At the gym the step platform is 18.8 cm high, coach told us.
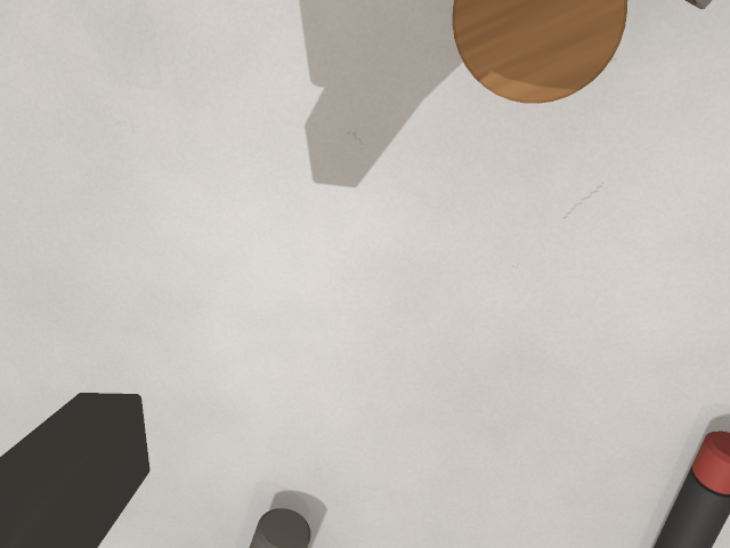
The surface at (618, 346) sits 14.1 cm from the camera.
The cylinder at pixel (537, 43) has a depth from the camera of 9.5 cm.
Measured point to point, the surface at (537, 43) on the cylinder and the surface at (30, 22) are 9.9 cm apart.
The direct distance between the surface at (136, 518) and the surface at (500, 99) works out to 15.3 cm.
